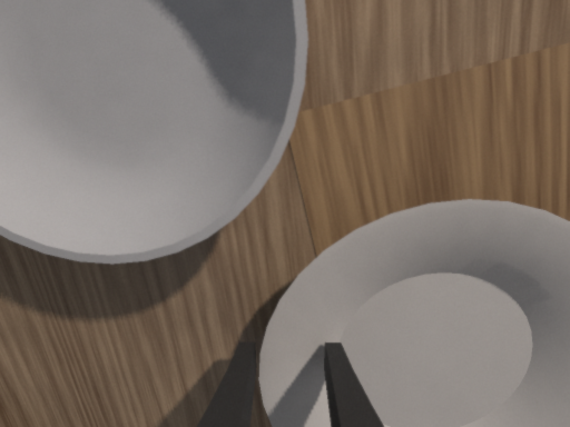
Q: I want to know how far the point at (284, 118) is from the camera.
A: about 87 millimetres
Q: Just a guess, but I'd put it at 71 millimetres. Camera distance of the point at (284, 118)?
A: about 87 millimetres
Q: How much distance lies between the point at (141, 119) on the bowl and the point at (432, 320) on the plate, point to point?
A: about 132 millimetres
